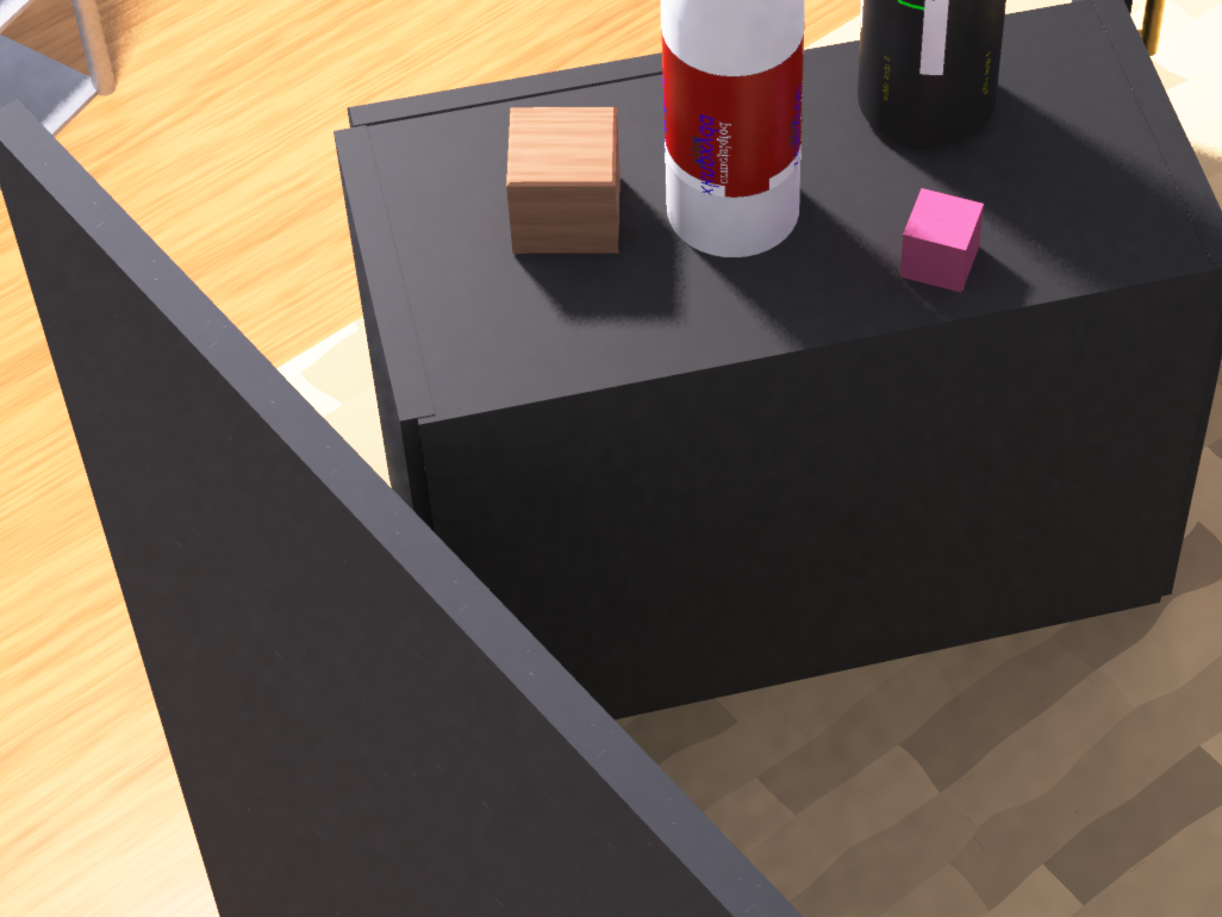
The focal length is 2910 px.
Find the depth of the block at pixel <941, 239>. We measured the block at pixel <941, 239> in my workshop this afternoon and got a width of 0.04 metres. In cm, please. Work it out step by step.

Real span ≈ 4.0 cm, as given
Edges: (904, 231), (976, 249)
Apparent span = √((976 - 904)² + (249 - 231)²) = 74 px
Depth = focal length × real span / apparent span = 2910 × 4.0 / 74 = 157.3 cm
